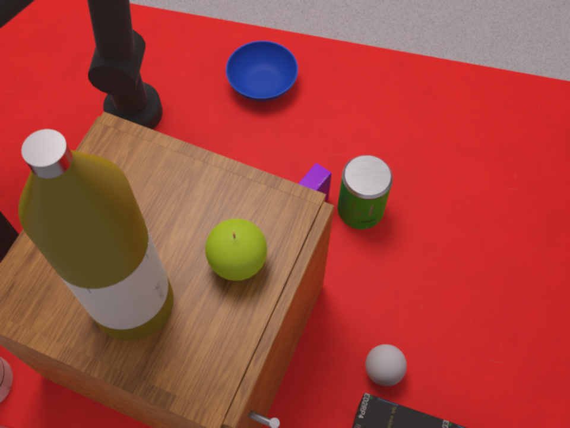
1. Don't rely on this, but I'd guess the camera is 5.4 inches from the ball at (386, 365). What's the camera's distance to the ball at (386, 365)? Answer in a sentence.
The distance between the lens and the ball at (386, 365) is 36.2 inches.
